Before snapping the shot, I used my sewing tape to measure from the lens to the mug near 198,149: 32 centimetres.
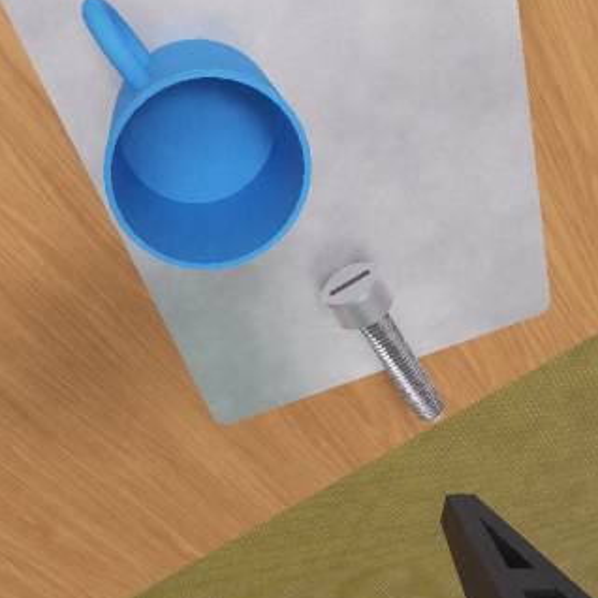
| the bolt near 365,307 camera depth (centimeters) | 35 |
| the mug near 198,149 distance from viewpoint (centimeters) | 32 |
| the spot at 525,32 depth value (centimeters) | 33 |
